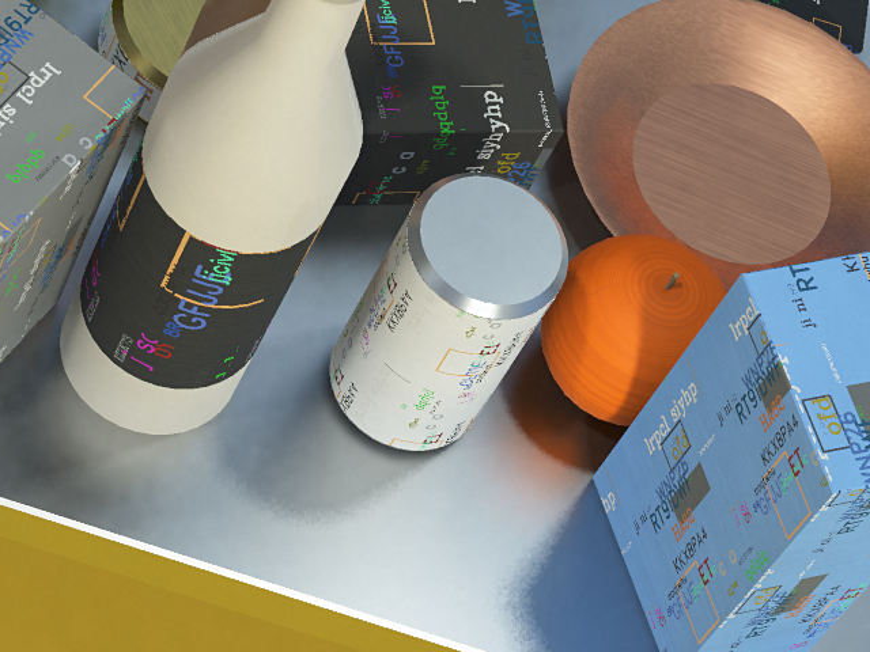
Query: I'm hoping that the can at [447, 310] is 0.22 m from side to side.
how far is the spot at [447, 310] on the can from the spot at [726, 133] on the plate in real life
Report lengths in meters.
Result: 0.27 m
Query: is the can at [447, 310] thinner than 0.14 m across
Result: Yes
